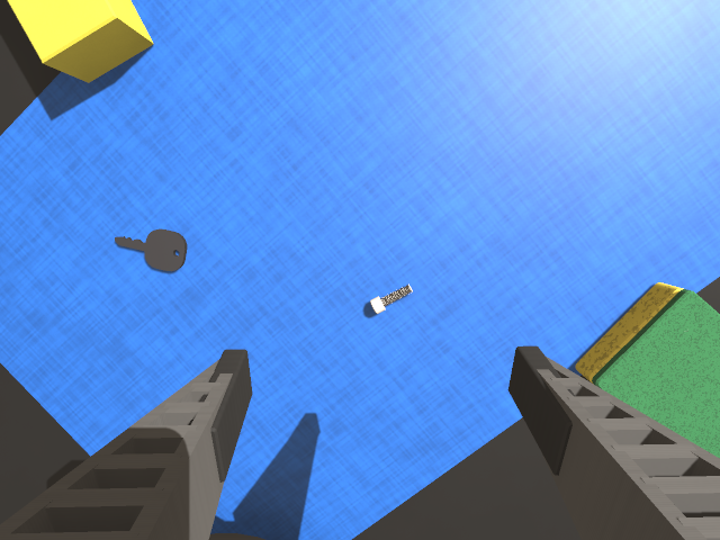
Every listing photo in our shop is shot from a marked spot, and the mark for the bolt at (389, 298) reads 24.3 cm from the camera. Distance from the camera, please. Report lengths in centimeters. 24.3
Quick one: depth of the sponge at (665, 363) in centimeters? 22
